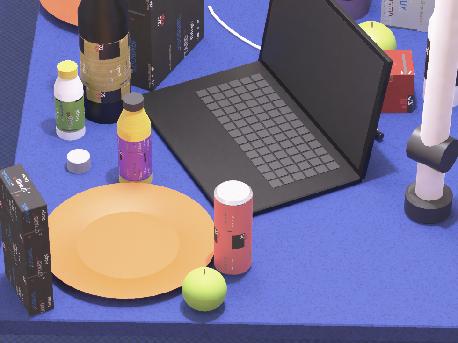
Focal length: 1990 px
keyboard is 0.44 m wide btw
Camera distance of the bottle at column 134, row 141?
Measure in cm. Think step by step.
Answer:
Physical size ≈ 4.9 cm
Endpoints: (117, 138), (151, 137)
Size in the image = √((151 - 117)² + (138 - 137)²) = 34 px
Distance from the camera = focal length × physical size / size in the image = 1990 × 4.9 / 34 = 286.8 cm
